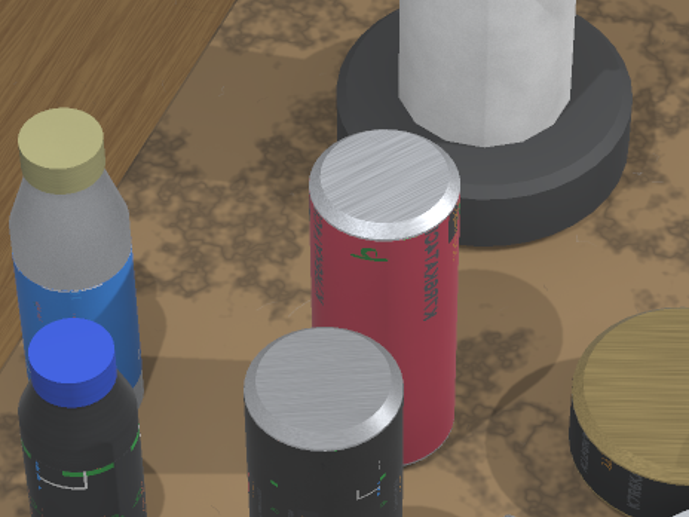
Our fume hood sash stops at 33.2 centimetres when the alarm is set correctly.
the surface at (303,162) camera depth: 134.3 centimetres
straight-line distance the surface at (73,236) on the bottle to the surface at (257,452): 12.4 centimetres
